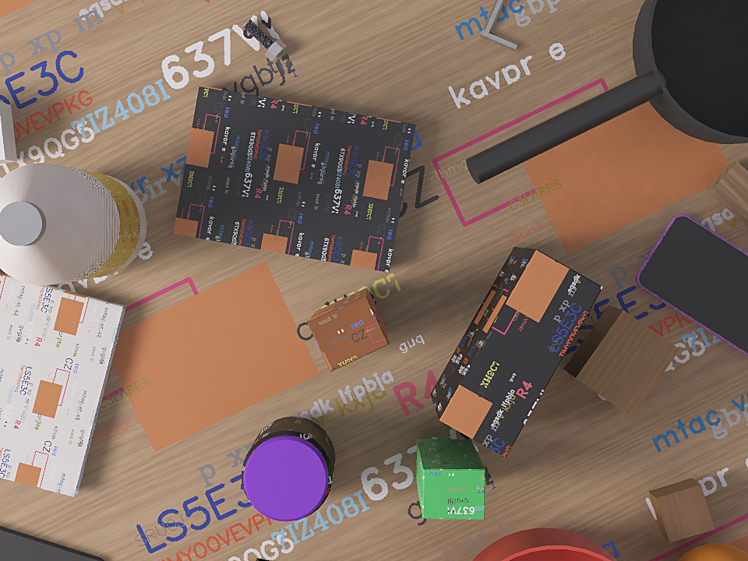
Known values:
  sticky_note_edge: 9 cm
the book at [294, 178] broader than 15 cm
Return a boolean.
false
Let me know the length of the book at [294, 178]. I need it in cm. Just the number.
18
